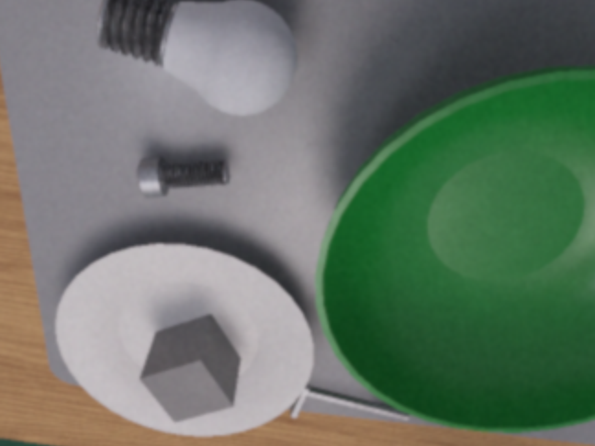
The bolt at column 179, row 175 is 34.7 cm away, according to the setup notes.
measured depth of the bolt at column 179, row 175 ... 34.7 cm.
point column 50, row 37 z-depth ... 32.6 cm.
